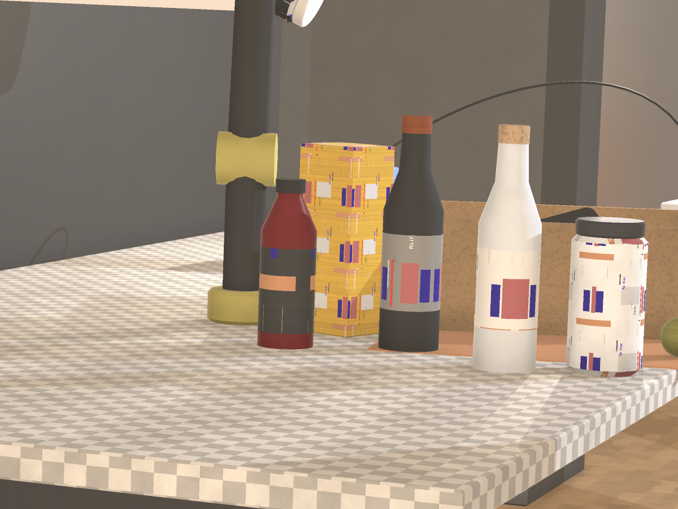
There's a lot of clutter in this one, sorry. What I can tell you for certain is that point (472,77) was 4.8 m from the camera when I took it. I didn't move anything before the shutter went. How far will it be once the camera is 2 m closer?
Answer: That comes to 2.8 m.
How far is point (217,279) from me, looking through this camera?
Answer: 2.94 m.
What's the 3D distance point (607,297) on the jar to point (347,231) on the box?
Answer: It comes to 0.33 m.
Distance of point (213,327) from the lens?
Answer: Depth: 2.49 m.
